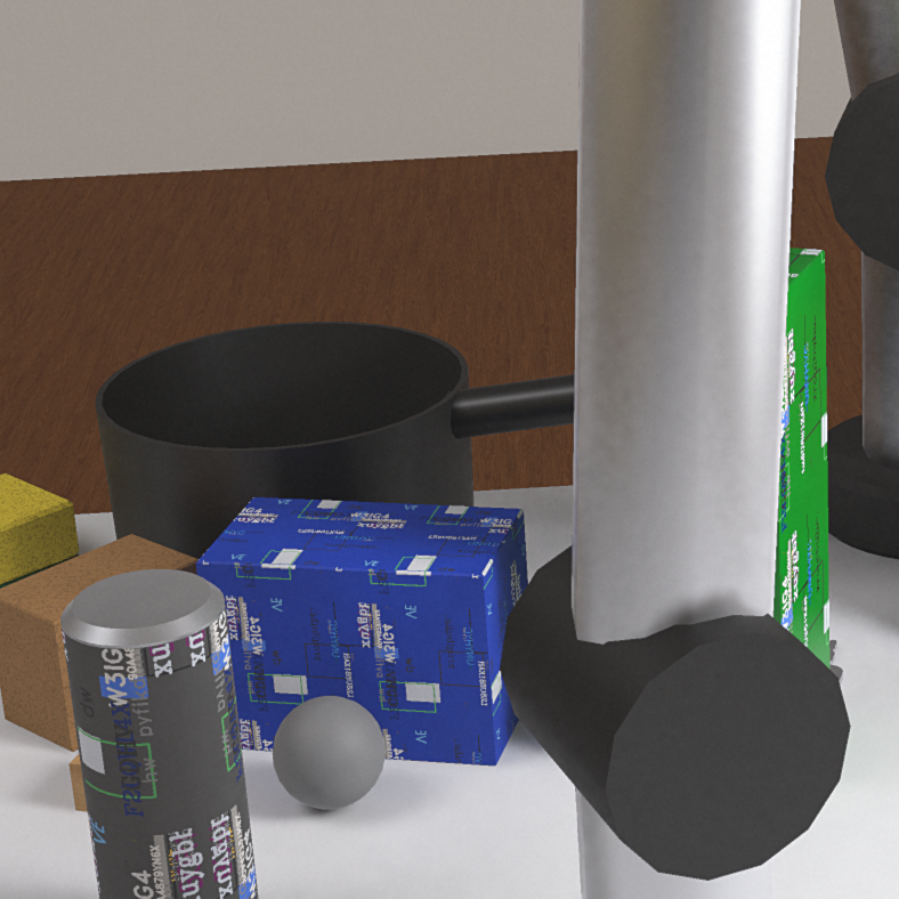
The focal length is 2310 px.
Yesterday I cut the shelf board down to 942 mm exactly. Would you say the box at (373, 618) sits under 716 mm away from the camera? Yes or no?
no

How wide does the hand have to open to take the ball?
Roughly 42 mm.

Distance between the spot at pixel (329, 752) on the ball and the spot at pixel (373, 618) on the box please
approx 60 mm

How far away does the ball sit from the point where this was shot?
The depth is 863 mm.

